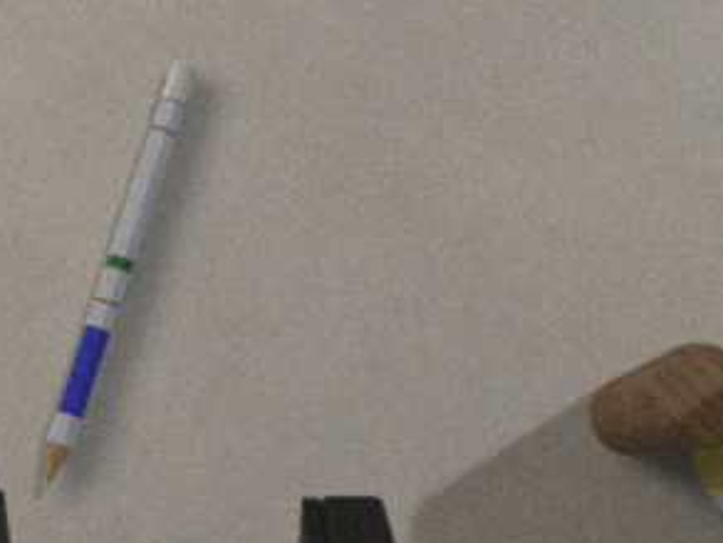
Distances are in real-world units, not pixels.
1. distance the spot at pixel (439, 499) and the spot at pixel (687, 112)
Estimated: 137 mm.
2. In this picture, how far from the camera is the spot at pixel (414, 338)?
Its depth is about 298 mm.
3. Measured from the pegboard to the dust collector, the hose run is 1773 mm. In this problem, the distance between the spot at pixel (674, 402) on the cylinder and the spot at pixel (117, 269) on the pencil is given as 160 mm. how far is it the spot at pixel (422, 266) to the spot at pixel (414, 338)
I get 22 mm.
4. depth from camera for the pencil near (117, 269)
293 mm from the camera.
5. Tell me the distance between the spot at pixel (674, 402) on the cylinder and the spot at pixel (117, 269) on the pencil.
The stated value is 160 mm.
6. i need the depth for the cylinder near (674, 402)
It's 223 mm away.
